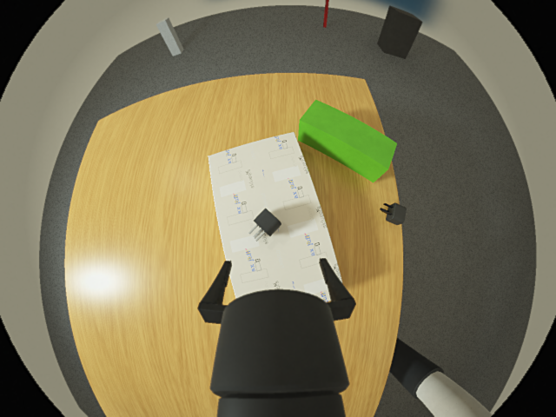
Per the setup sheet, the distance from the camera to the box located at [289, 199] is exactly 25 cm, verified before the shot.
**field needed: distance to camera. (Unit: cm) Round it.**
25

